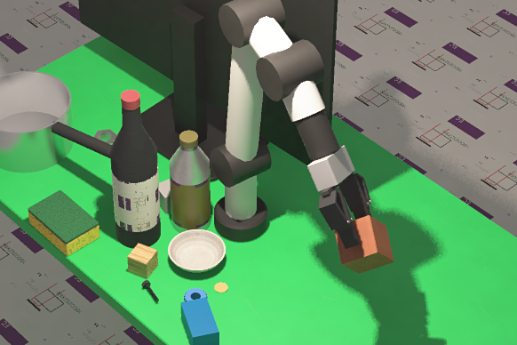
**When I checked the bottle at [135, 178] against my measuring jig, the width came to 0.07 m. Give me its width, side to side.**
The width across the bottle at [135, 178] works out to 0.07 m.

